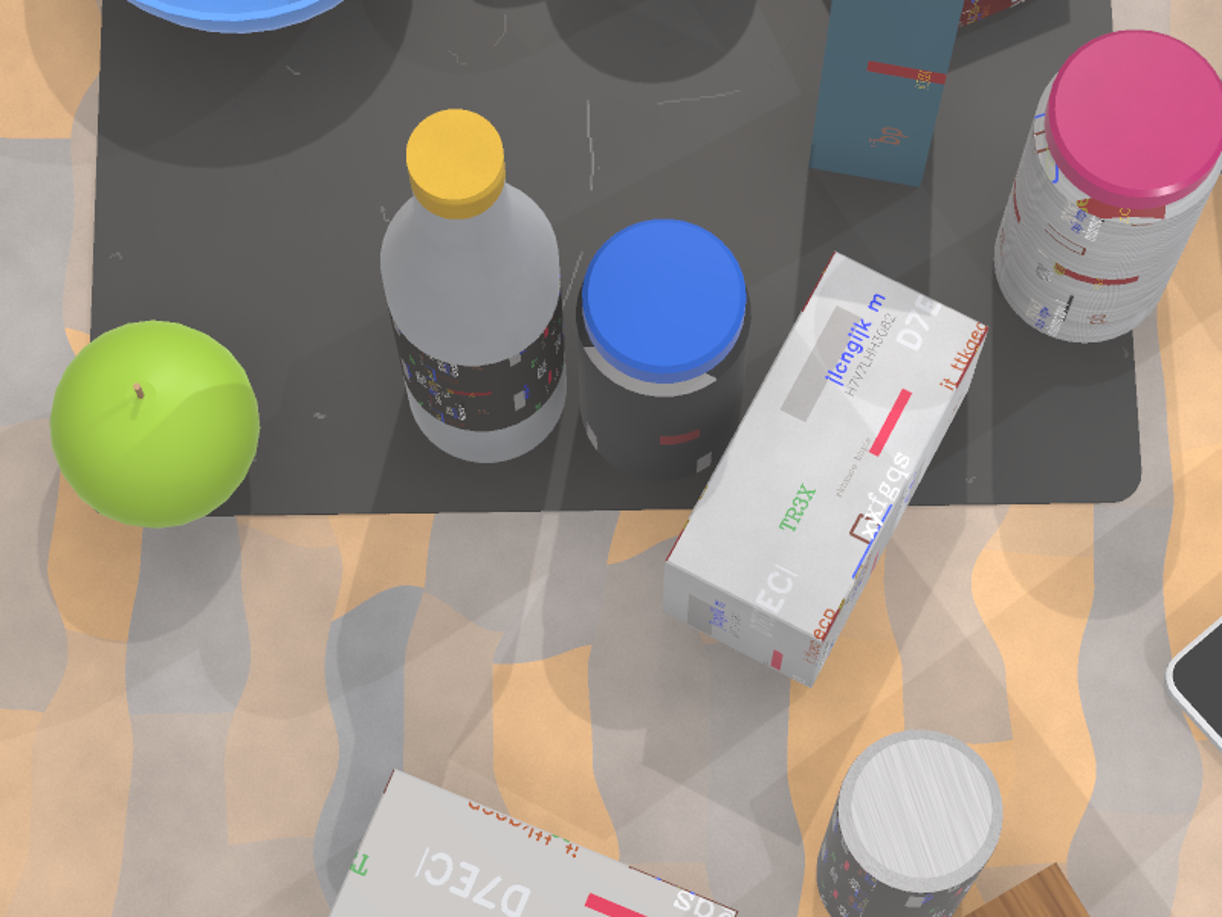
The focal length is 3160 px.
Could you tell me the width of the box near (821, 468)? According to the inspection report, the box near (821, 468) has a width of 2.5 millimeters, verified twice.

That 2.5 millimeters doesn't fit this picture. I'd estimate 66 millimeters.

